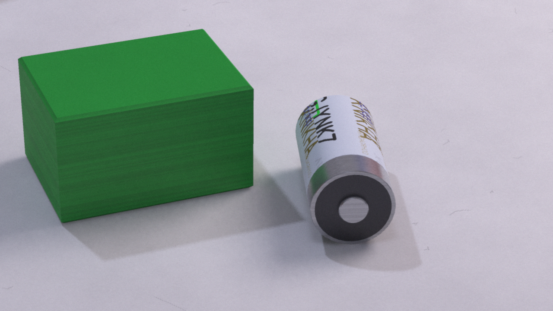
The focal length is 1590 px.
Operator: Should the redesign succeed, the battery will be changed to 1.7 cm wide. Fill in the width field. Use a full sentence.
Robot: The battery has a width of 2.5 cm.
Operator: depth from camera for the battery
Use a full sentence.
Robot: Seen from the camera, the battery lies at a depth of 47.4 cm.
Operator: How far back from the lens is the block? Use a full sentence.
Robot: Measured from the camera, the block is 48.6 cm away.
